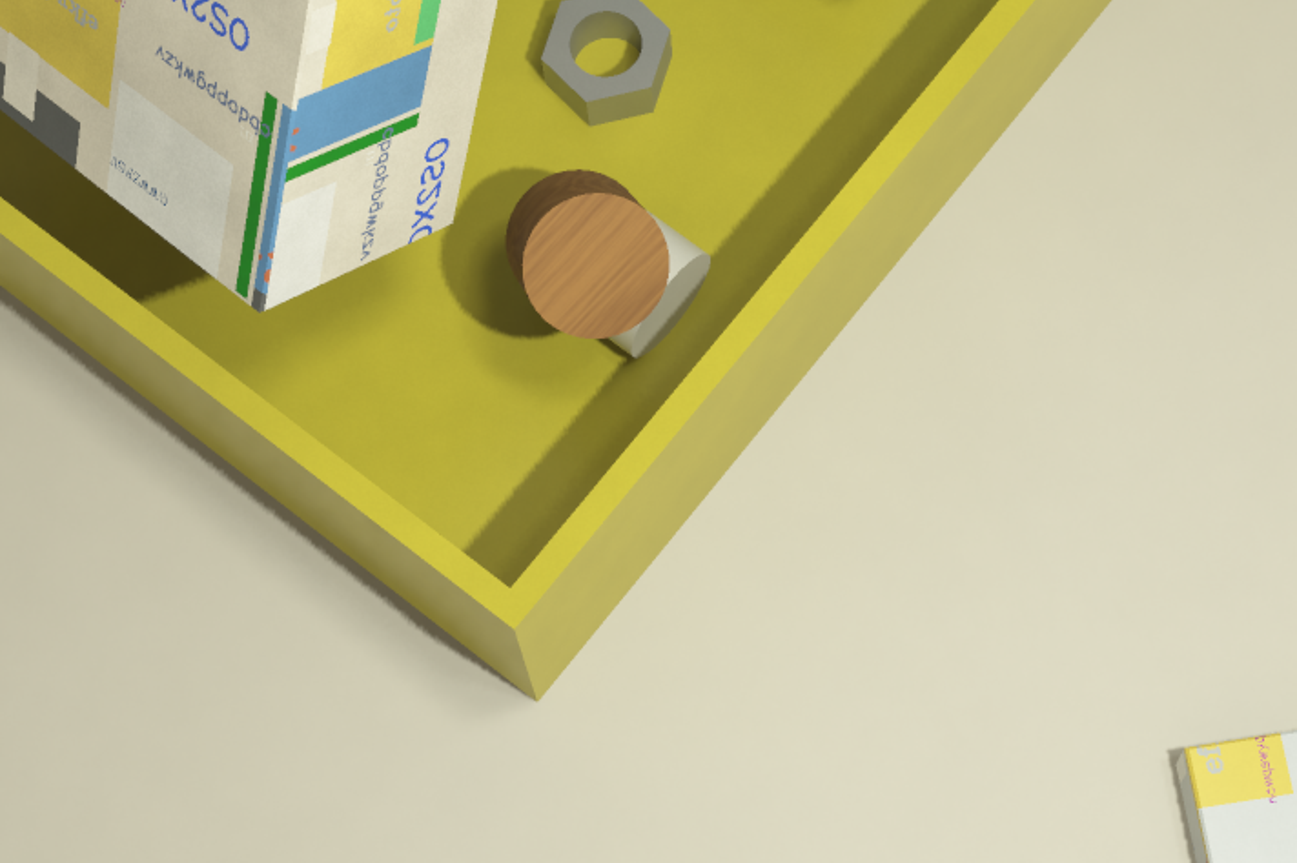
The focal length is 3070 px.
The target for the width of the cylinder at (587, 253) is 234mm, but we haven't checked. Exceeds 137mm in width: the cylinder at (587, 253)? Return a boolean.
False
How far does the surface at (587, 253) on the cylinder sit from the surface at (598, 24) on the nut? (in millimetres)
114mm
